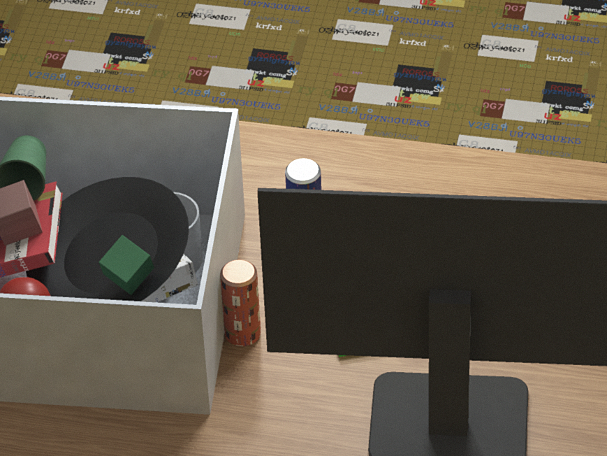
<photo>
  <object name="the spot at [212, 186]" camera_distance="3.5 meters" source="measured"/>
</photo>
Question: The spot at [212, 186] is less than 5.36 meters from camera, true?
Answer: yes

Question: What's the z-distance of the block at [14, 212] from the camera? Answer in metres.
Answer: 3.31 meters

